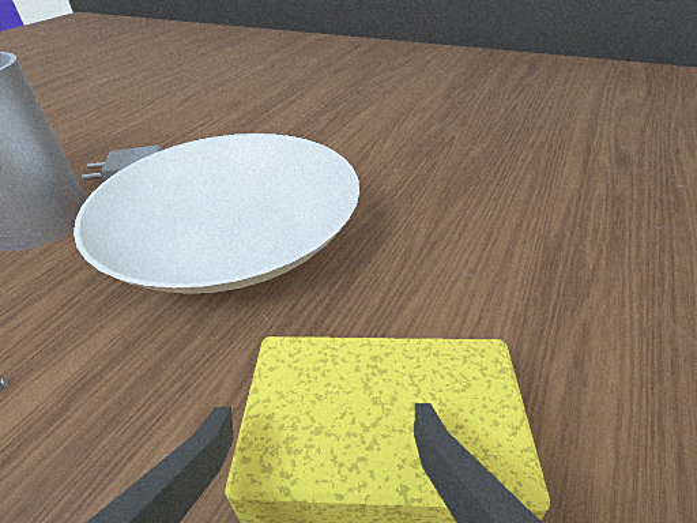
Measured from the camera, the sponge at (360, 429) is 16.3 cm away.
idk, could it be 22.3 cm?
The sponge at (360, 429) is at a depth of 16.3 cm.
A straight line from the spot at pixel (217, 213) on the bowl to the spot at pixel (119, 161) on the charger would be 11.3 cm long.
